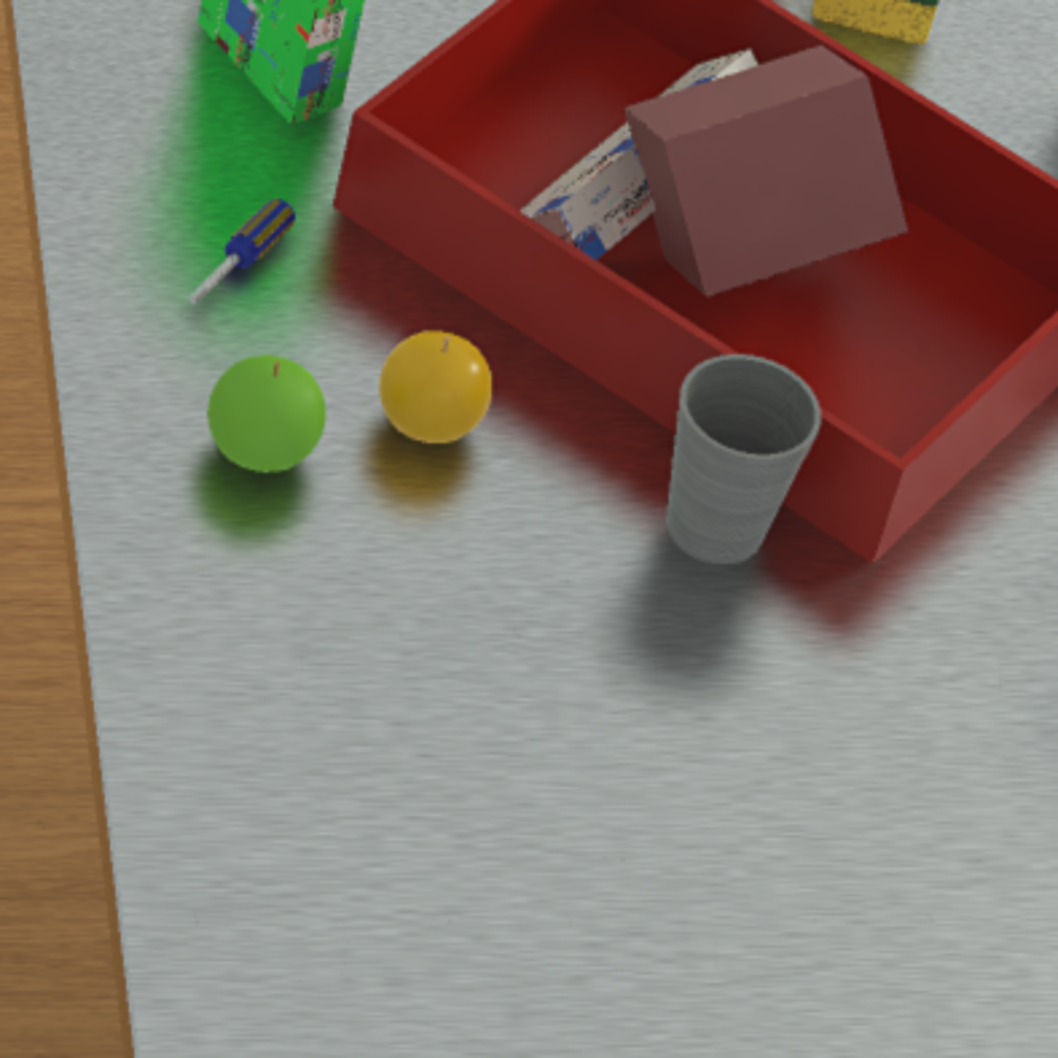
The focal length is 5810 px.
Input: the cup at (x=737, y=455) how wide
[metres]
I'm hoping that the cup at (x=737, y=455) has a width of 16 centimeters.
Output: 0.07 metres
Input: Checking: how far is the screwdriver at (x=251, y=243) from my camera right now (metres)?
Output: 3.24 metres
